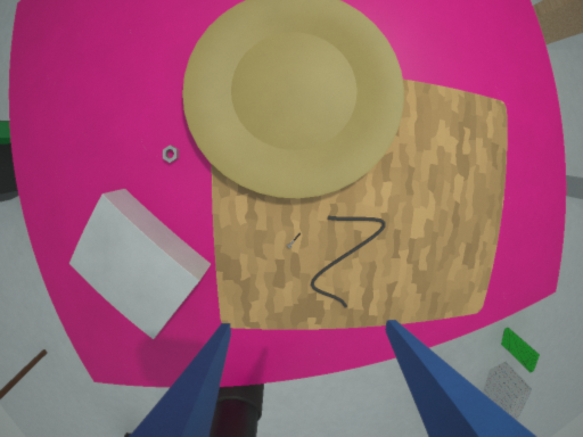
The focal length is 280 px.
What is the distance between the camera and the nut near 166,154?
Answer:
13 in
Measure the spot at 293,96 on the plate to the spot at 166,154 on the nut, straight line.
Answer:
6.9 in
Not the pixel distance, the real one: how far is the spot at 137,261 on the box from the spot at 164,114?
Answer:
7.5 in
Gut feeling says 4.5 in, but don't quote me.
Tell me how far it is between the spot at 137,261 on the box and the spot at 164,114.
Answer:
7.5 in
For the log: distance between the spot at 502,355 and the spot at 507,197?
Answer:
79.3 in
